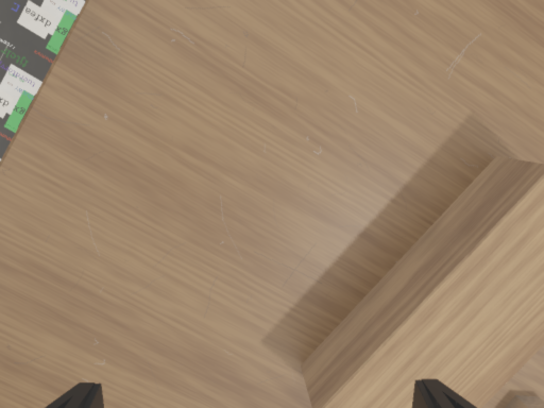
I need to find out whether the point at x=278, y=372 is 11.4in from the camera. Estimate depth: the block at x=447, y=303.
Close to 8.5in.
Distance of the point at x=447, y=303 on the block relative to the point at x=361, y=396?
Roughly 2.3in in a straight line.
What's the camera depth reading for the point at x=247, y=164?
Somewhere near 9.5in.
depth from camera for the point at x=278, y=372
Somewhere near 10.4in.
